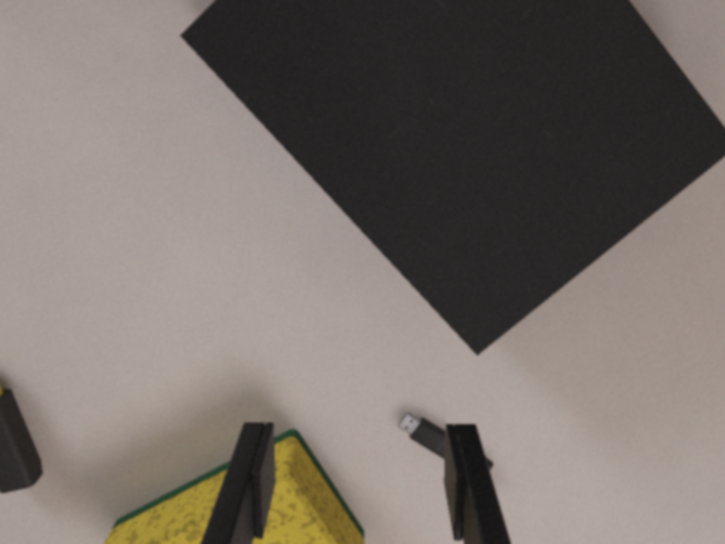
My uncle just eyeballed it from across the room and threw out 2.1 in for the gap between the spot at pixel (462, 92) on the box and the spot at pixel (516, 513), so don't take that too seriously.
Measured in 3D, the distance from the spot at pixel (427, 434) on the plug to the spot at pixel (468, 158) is 5.1 in.
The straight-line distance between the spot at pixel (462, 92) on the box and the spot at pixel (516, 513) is 7.7 in.
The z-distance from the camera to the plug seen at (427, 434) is 11.7 in.
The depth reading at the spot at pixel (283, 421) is 11.9 in.
